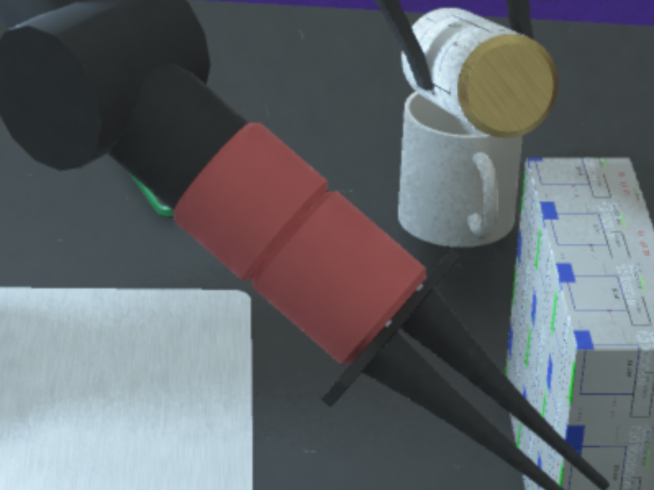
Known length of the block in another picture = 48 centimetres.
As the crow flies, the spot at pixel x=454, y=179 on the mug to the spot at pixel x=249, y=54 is 33 centimetres.
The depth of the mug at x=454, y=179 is 153.5 centimetres.
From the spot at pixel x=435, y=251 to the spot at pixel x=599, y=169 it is 25.4 centimetres.
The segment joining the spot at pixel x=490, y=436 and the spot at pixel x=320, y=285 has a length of 10.5 centimetres.
